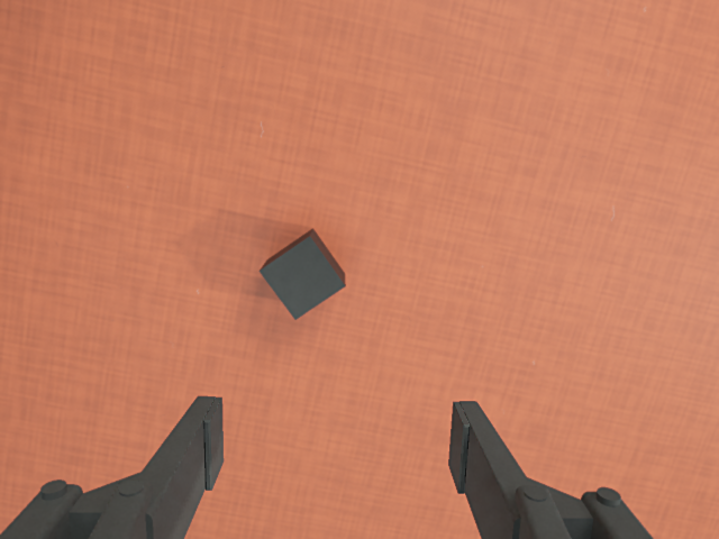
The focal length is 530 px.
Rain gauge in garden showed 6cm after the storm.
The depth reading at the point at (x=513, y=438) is 30.1cm.
